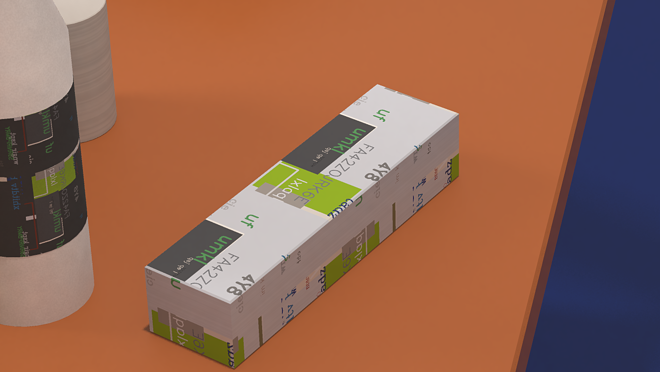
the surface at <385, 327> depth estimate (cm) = 113
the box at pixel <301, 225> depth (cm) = 113
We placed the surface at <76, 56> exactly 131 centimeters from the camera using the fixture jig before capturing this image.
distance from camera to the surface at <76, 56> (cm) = 131
